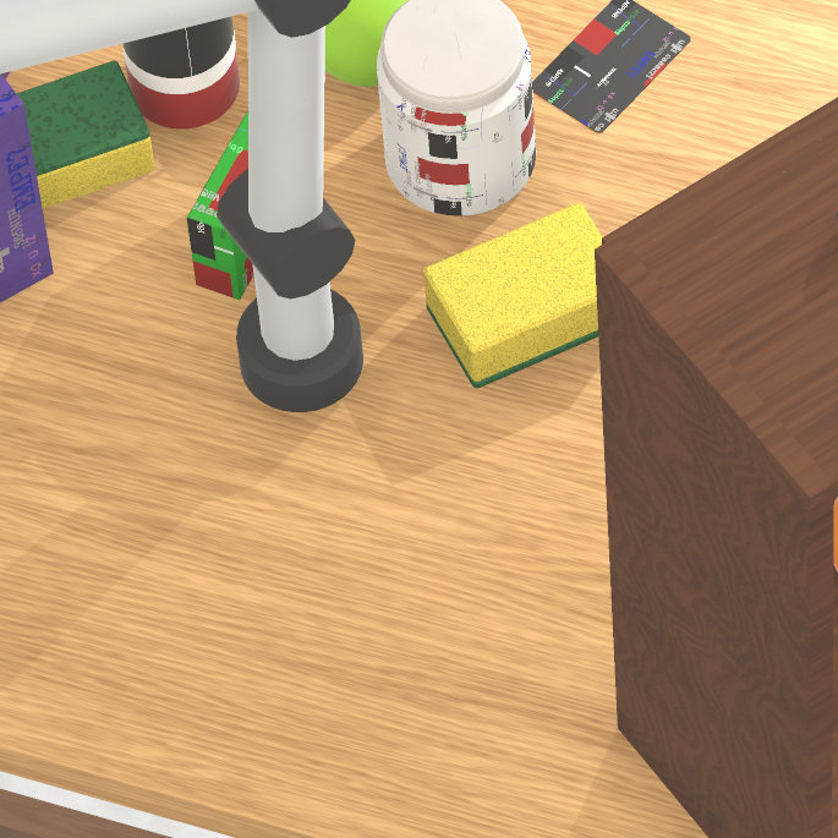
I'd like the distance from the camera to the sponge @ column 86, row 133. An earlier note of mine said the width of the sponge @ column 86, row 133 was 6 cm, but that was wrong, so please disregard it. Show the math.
True size ≈ 6.5 cm
Edge pixels: (32, 150), (140, 113)
Size in the image = √((140 − 32)² + (150 − 113)²) = 114 px
Focal length ≈ 6450 px
Depth = focal length × true size / size in the image = 6450 × 6.5 / 114 = 367.8 cm
